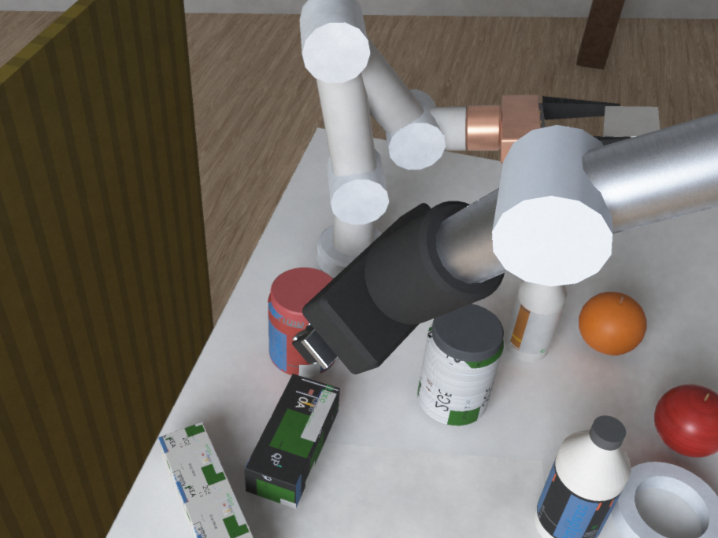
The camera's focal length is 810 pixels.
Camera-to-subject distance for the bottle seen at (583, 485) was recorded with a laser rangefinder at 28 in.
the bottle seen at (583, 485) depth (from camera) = 28 in
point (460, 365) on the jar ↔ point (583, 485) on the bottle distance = 6 in
